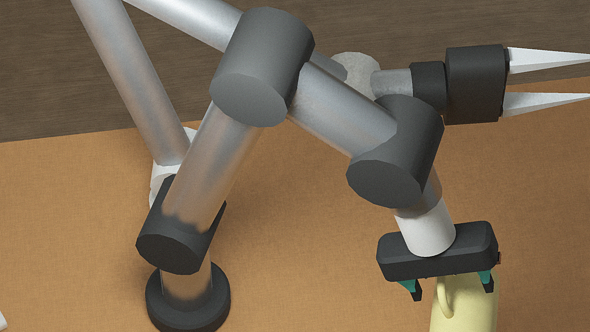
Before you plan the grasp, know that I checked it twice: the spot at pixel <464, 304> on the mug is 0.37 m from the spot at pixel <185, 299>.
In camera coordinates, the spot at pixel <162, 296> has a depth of 2.05 m.
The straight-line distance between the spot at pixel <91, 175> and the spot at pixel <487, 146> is 0.55 m.
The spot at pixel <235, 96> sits 1.61 m from the camera.
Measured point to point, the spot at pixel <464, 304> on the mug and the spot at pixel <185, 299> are 0.37 m apart.
